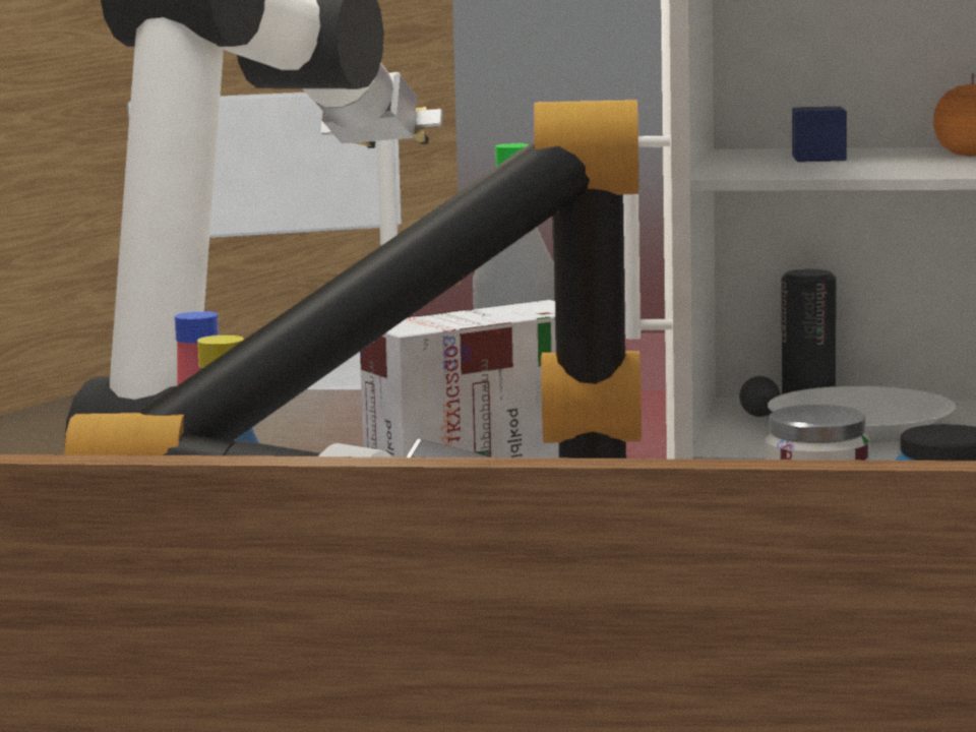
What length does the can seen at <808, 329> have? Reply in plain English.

12 cm.

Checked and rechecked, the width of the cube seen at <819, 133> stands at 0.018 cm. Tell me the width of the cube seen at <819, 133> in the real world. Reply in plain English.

Roughly 5 cm. The 0.018 cm figure must have the wrong number or unit.

